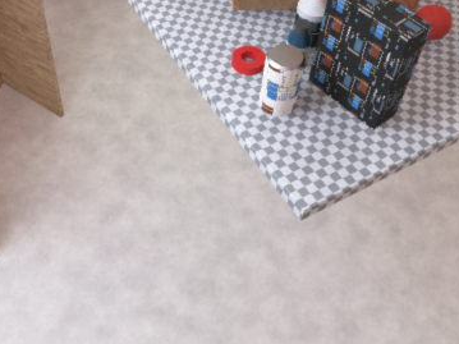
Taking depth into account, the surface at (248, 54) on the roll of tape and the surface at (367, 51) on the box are 260 mm apart.
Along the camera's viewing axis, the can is 1027 mm out.
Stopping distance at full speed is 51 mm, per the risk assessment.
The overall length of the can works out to 130 mm.
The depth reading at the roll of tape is 1194 mm.
